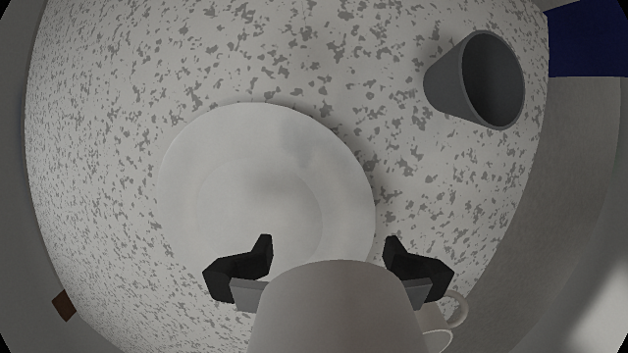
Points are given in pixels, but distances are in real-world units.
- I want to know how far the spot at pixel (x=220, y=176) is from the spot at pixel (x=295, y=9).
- 18.4 centimetres
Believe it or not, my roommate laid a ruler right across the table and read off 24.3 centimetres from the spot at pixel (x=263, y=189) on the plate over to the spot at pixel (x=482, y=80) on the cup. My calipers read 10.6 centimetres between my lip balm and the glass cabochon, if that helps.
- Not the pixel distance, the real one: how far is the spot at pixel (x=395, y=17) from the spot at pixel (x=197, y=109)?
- 22.2 centimetres
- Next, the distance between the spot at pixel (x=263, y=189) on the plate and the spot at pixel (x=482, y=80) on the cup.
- 24.3 centimetres
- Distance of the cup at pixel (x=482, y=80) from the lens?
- 15.1 centimetres
